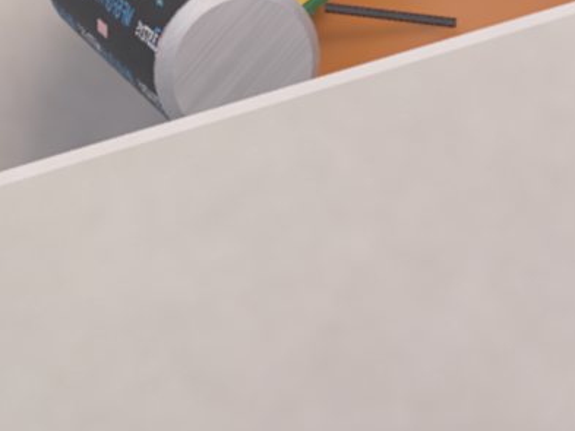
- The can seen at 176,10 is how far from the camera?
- 50.7 centimetres
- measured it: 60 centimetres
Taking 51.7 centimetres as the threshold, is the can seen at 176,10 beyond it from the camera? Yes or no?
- yes
